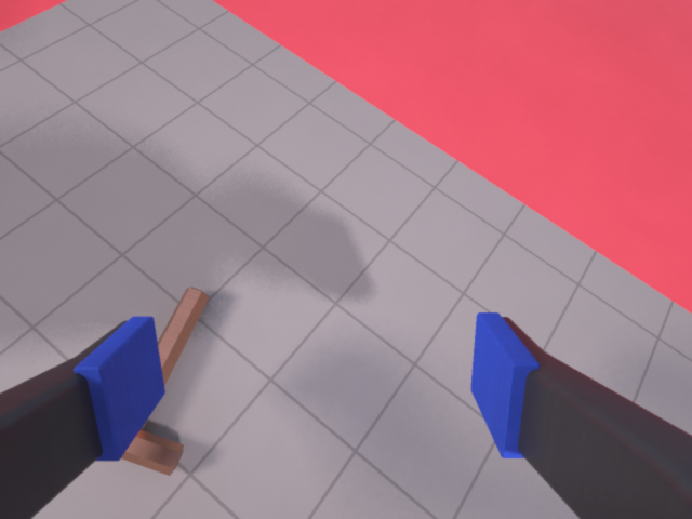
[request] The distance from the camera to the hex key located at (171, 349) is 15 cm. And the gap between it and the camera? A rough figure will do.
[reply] The z-distance from the camera to the hex key located at (171, 349) is 15 cm.
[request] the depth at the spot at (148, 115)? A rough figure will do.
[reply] The depth of the spot at (148, 115) is 20 cm.
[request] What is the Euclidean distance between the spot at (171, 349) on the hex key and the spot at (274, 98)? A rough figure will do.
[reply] As the crow flies, the spot at (171, 349) on the hex key to the spot at (274, 98) is 13 cm.
